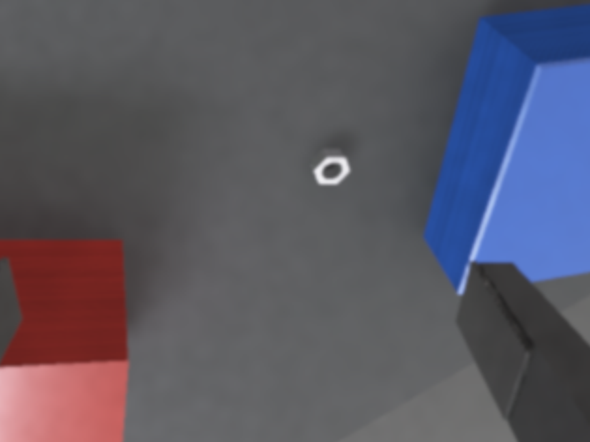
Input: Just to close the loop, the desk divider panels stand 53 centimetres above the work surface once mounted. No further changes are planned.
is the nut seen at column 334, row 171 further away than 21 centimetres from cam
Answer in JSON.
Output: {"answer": false}
